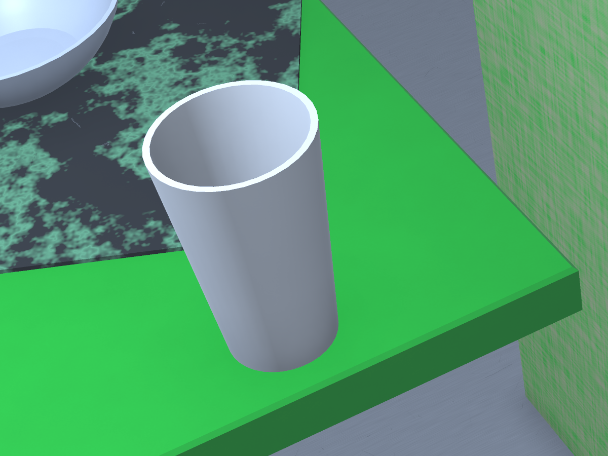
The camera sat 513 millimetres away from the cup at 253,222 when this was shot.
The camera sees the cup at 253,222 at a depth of 513 millimetres.
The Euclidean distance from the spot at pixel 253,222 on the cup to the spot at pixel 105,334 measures 114 millimetres.
